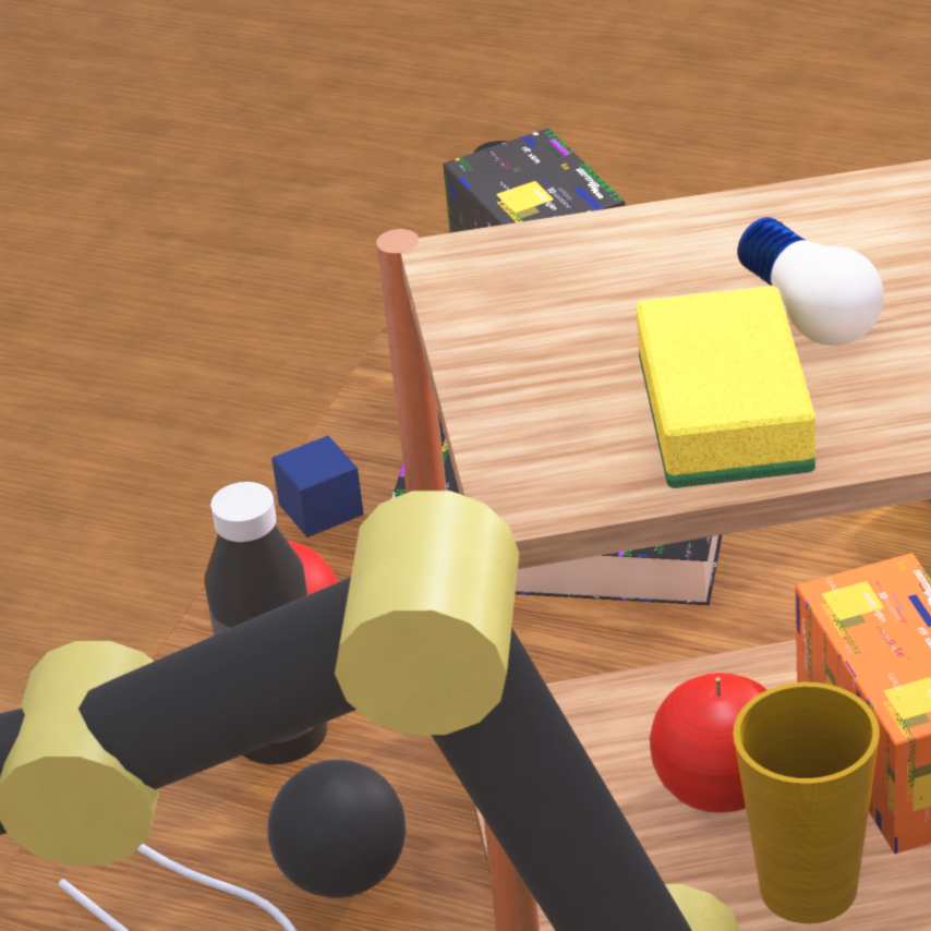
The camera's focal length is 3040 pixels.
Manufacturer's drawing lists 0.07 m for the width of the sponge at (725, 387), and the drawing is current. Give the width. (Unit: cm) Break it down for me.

Actual size ≈ 7.0 cm (your figure)
No estimate is needed, so the answer is 7.0 cm.
